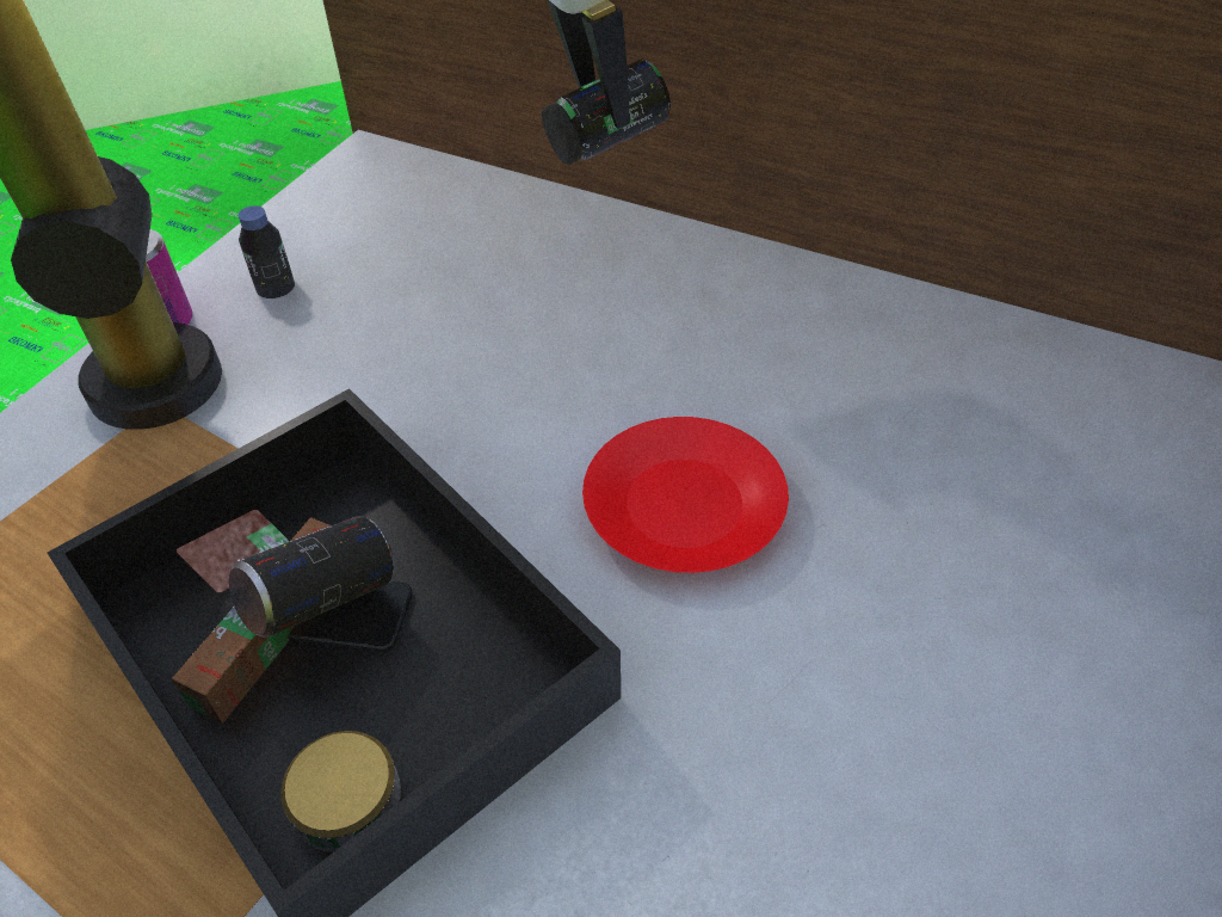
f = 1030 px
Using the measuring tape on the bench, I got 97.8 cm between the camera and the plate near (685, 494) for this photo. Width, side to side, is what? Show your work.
Distance from the camera ≈ 97.8 cm, as given
Edge pixels: (582, 494), (788, 494)
Span in the image = 788 - 582 = 206 px
Physical span = distance from the camera · span in the image / focal length = 97.8 · 206 / 1030 = 19.6 cm
